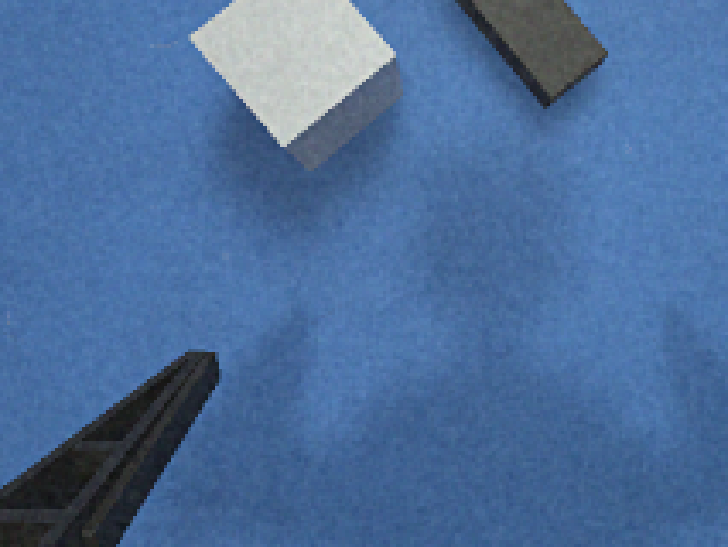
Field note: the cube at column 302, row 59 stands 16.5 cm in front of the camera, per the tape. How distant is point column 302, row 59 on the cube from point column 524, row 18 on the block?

approximately 6.6 cm

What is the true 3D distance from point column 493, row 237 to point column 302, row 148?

approximately 6 cm

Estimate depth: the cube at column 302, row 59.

16.5 cm

